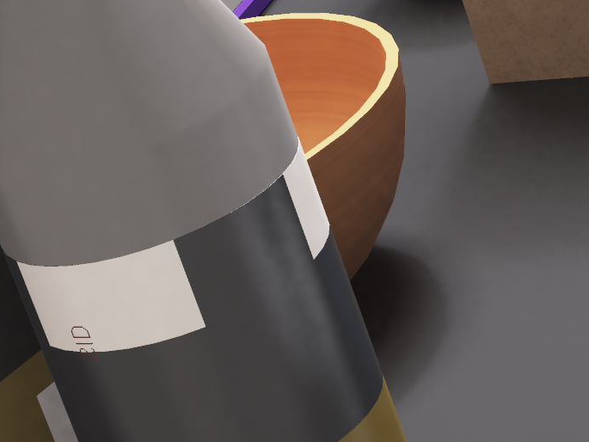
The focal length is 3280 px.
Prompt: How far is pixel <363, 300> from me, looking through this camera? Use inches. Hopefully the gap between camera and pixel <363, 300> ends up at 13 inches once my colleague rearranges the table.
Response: 30.8

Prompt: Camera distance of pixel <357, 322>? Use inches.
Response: 23.4

